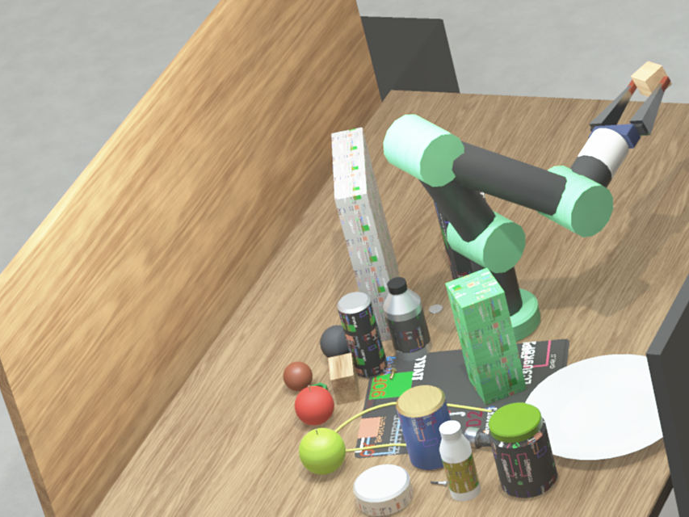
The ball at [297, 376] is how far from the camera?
15.9 ft

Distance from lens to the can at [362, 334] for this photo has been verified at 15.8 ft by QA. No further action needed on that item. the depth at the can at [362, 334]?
15.8 ft

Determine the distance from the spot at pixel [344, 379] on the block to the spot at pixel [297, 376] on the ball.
0.3 ft

